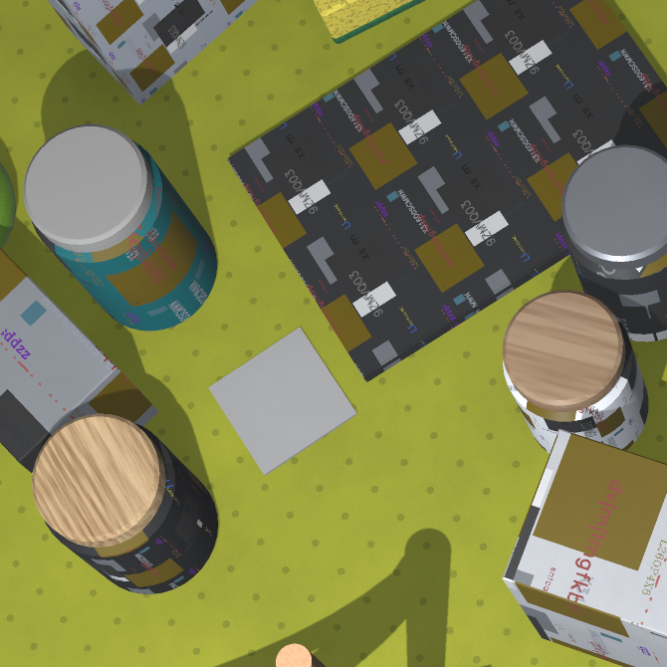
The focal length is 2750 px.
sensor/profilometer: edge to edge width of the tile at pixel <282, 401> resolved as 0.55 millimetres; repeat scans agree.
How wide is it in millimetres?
That 0.55 millimetres doesn't fit this picture. I'd estimate 55 millimetres.
